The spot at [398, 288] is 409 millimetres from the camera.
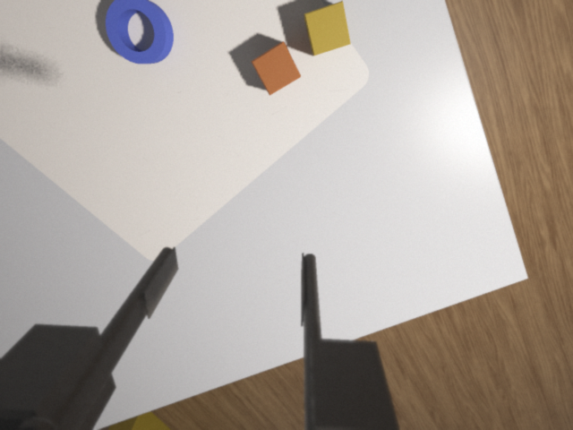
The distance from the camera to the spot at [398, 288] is 409 millimetres.
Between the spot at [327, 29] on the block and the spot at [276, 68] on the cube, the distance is 51 millimetres.
